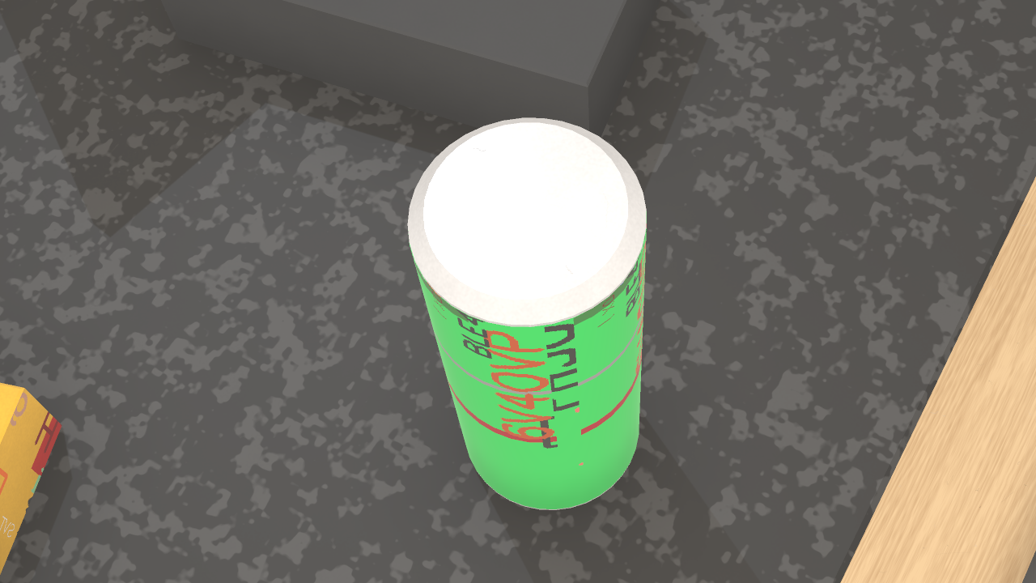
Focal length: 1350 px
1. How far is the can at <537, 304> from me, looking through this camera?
Roughly 28.6 centimeters.
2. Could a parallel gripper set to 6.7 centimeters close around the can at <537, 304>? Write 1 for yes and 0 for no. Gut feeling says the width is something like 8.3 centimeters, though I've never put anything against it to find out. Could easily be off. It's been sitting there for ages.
1
